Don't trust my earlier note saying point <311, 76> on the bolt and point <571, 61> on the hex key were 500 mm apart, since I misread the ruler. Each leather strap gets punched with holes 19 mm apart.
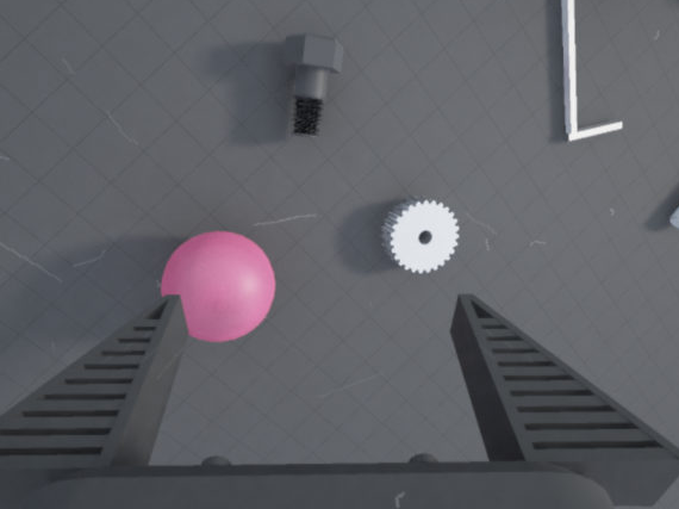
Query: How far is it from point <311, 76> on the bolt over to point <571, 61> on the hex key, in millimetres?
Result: About 118 mm.
